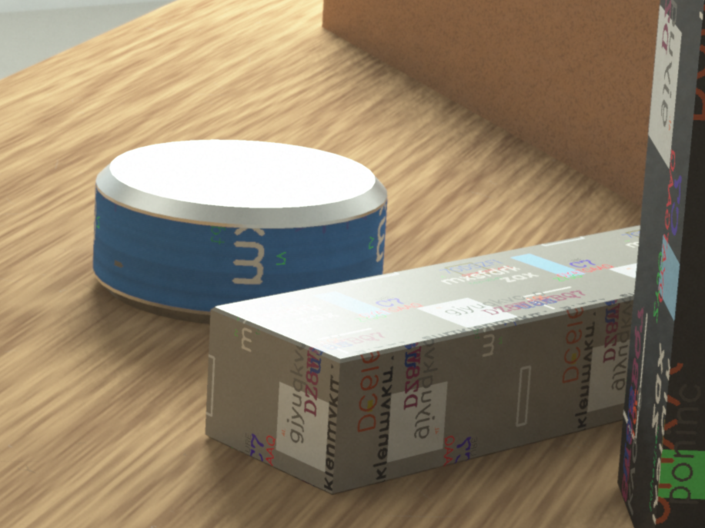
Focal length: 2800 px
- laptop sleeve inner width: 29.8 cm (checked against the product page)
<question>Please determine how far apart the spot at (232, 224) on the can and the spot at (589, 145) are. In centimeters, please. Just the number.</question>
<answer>23.3</answer>
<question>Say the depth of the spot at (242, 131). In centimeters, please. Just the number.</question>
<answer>101.5</answer>
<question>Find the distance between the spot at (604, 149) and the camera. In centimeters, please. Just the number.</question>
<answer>96.7</answer>
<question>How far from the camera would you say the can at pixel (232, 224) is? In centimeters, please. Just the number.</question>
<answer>77.7</answer>
